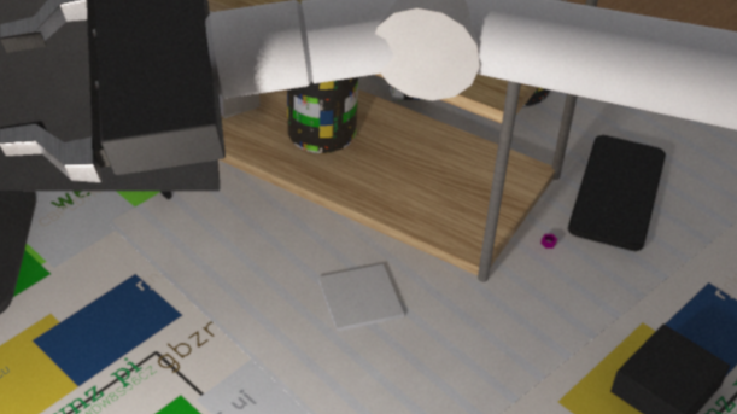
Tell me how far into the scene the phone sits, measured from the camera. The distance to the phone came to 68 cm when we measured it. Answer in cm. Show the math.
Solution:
Depth = 68.0 cm (your figure)
No estimate is needed, so the answer is 68.0 cm.
